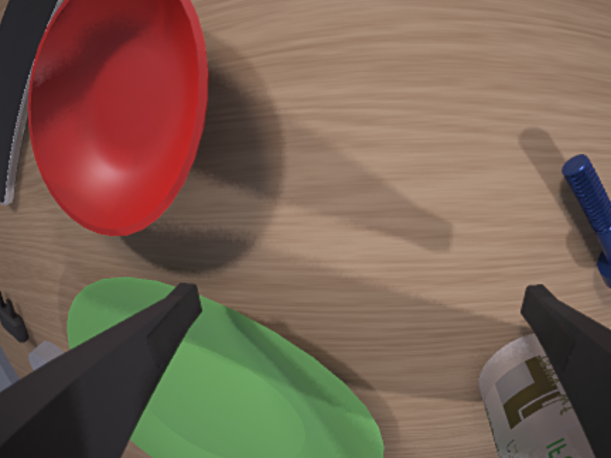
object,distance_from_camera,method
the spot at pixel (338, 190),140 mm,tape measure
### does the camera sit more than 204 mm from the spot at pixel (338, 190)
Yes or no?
No.

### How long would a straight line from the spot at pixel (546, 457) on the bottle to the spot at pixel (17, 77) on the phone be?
It comes to 364 mm.

